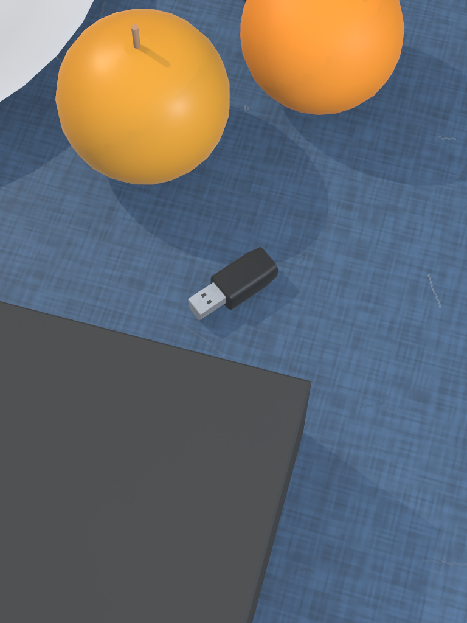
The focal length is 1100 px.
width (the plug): 1.4 centimeters
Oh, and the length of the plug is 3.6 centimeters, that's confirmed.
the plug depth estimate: 41 centimeters
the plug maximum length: 3.6 centimeters
